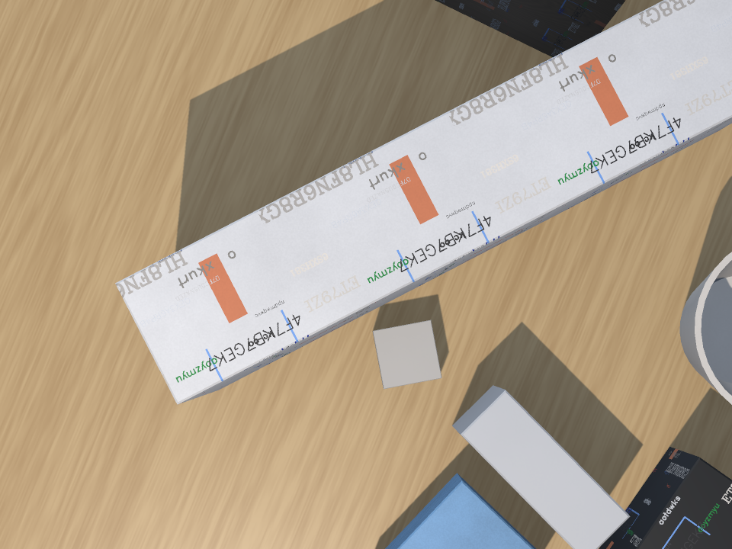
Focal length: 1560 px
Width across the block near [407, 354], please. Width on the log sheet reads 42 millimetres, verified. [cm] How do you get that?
Real size = 4.2 cm (as stated)
Answer: 4.2 cm
